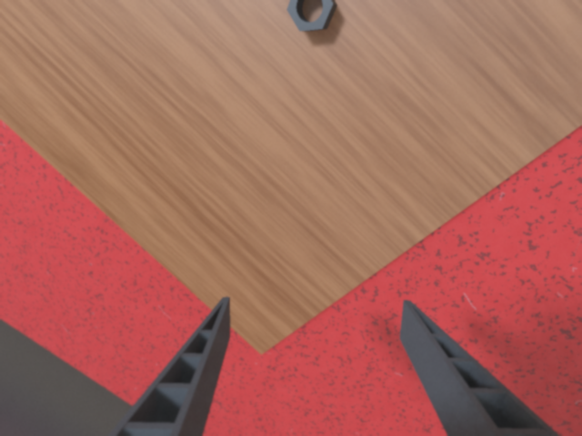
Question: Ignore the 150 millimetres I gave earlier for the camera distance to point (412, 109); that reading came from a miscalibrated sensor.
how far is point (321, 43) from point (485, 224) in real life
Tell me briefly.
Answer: From point (485, 224) to point (321, 43) it is 127 millimetres.

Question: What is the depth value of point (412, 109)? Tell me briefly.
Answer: The camera is separated from point (412, 109) by 185 millimetres.

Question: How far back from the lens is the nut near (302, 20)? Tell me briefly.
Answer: Measured from the camera, the nut near (302, 20) is 175 millimetres away.

